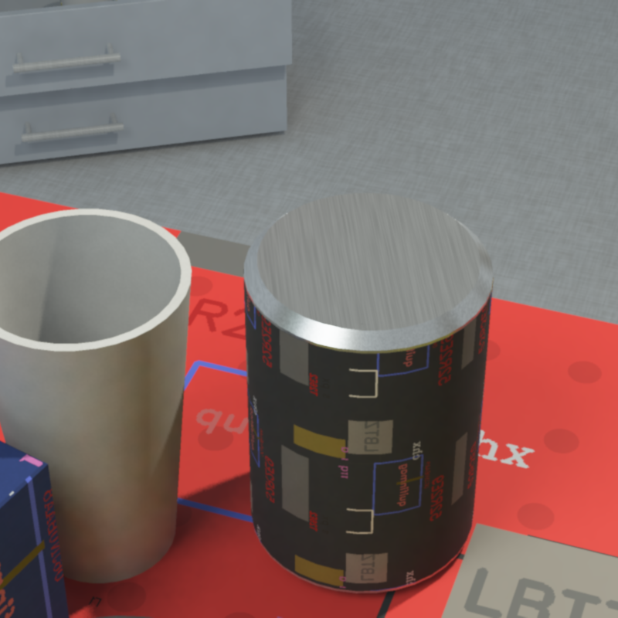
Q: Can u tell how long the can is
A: 12.6 cm.
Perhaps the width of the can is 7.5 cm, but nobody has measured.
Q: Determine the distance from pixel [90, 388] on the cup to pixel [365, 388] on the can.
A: 7.8 cm.
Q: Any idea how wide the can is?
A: 7.1 cm.
